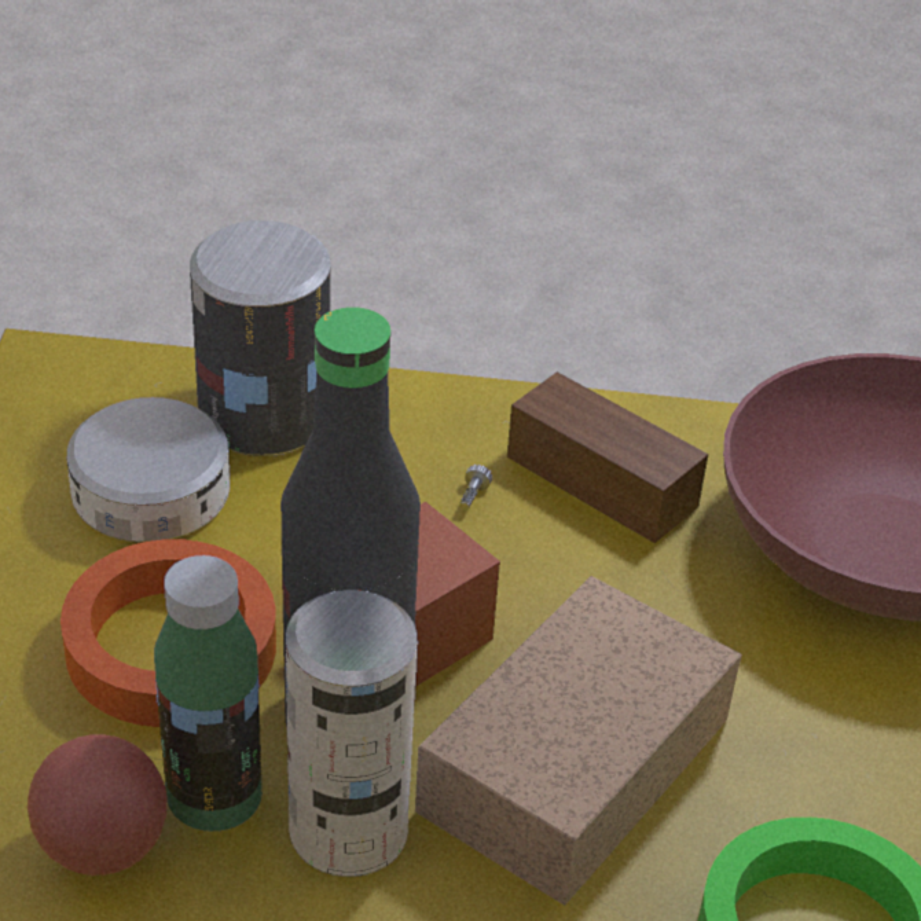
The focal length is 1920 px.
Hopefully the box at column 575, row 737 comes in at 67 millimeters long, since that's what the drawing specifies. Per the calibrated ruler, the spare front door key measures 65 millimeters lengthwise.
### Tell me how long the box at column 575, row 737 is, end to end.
About 145 millimeters

